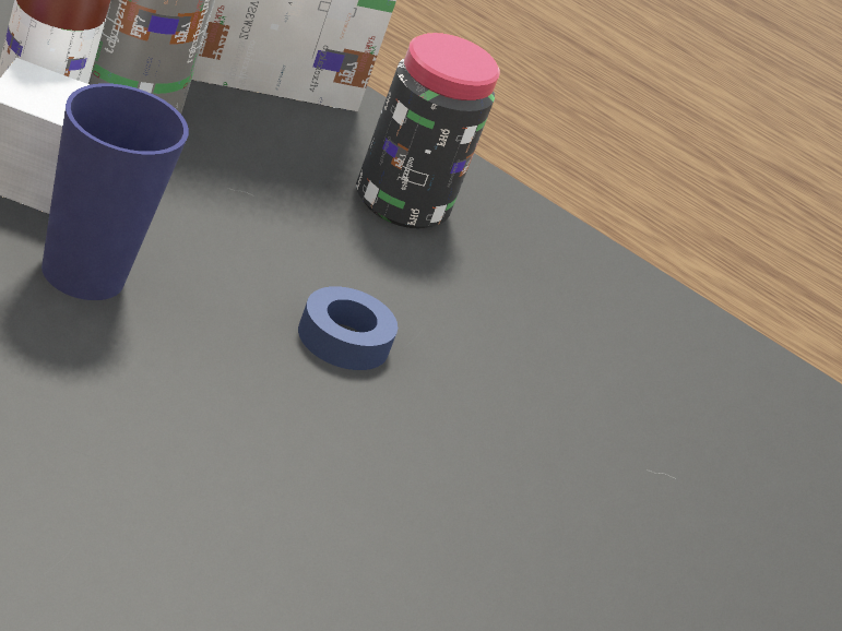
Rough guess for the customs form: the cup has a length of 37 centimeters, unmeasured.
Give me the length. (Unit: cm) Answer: 13 centimeters
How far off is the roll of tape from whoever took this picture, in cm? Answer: 135 centimeters
